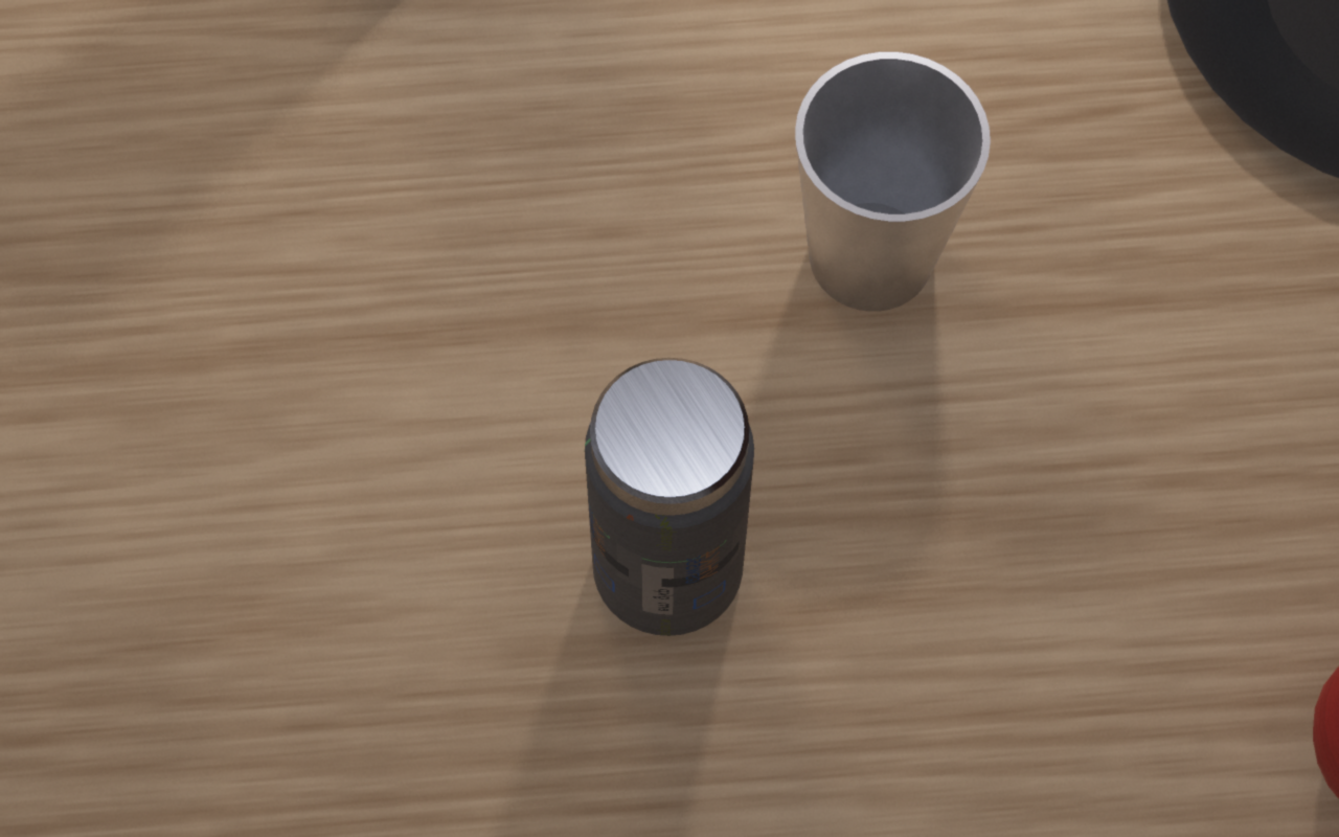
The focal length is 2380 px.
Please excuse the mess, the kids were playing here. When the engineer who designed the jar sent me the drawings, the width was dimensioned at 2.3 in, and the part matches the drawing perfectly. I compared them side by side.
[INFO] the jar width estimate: 2.3 in
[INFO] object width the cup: 2.9 in
